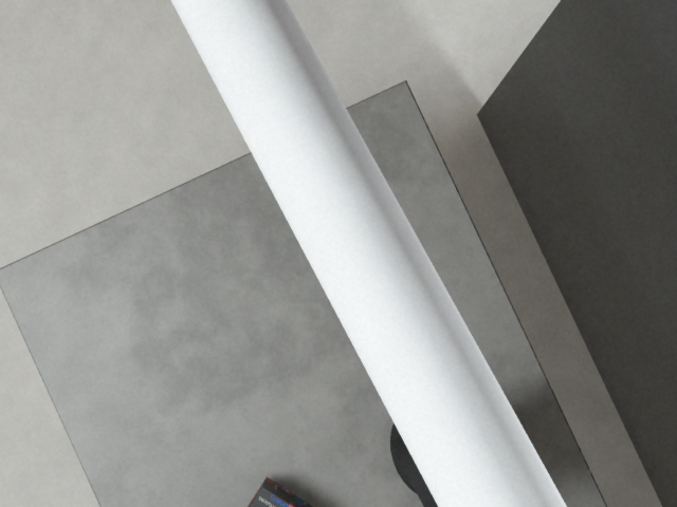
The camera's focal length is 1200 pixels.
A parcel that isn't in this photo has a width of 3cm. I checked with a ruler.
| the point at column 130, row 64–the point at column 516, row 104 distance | 78cm |
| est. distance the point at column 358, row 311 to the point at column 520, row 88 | 104cm |
